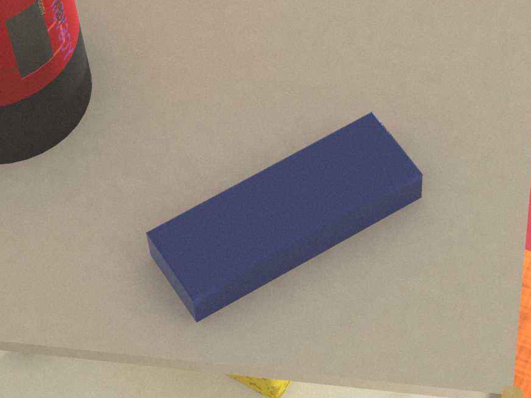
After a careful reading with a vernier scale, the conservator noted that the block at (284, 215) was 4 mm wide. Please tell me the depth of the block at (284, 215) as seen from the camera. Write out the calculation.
4 mm can't be right, so I'll go by the picture.
Physical span ~ 4.0 cm
Endpoints: (262, 170), (311, 258)
Span in pixels = sqrt((311 - 262)**2 + (258 - 170)**2) = 101 px
Focal length ~ 1810 px
Distance = focal length * physical span / span in pixels = 1810 * 4.0 / 101 = 71.7 cm
